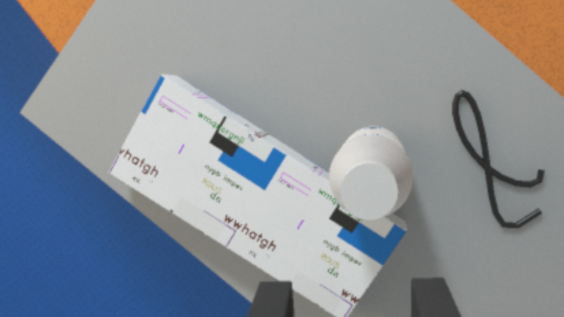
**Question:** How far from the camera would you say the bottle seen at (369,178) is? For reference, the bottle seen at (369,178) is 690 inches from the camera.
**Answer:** 690 inches can't be right. It looks like about 10.6 inches.

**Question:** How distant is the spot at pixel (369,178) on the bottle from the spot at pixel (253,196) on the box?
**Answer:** approx. 6.3 inches

